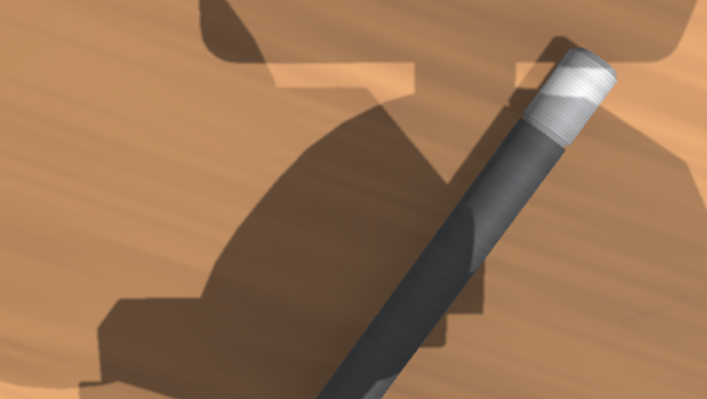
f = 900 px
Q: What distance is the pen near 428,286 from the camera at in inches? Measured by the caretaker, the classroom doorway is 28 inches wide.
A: approximately 5.5 inches
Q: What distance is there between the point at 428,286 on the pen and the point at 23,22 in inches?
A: approximately 2.9 inches
